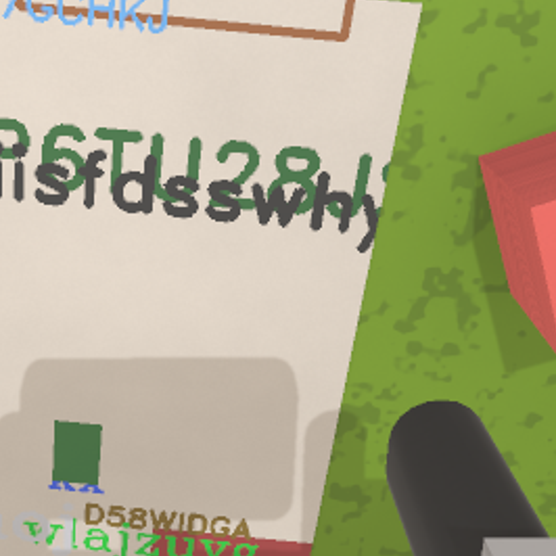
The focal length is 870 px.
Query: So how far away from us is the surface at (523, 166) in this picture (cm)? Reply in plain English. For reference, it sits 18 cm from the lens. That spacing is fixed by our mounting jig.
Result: The camera sees the surface at (523, 166) at a depth of 18 cm.
